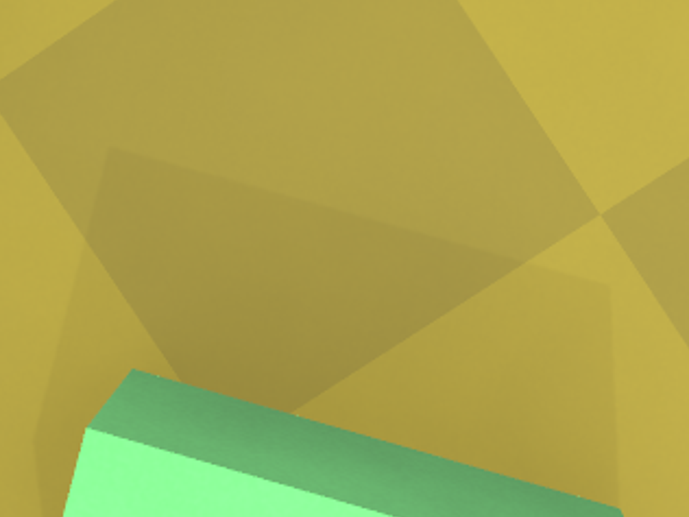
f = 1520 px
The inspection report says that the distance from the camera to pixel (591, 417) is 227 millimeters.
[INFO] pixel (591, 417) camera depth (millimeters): 227
